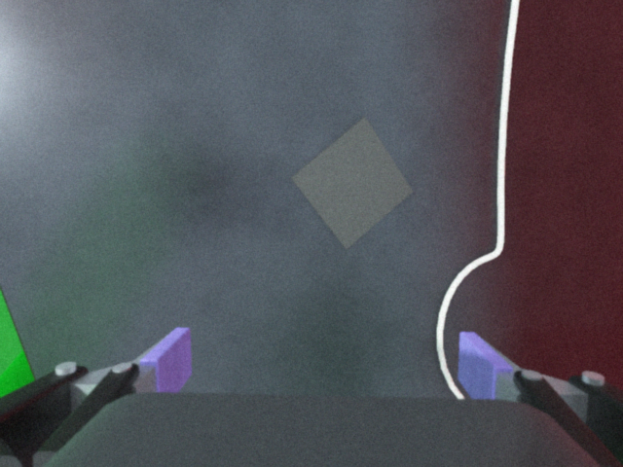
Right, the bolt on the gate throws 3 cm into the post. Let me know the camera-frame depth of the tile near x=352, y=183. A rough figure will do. 28 cm
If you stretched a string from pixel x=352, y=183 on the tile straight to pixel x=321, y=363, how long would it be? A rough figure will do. 15 cm
